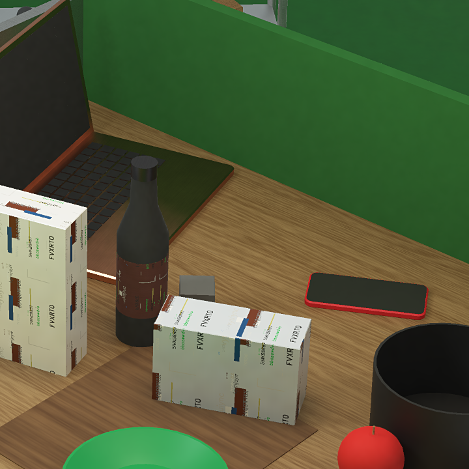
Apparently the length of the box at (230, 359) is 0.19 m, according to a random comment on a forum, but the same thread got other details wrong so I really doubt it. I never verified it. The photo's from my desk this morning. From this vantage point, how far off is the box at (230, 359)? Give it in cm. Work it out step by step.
Real size ≈ 17.0 cm
Edge pixels: (153, 346), (306, 372)
Size in the image = sqrt((306 - 153)^2 + (372 - 346)^2) = 155 px
Focal length ≈ 1950 px
Depth = focal length * real size / size in the image = 1950 * 17.0 / 155 = 213.9 cm
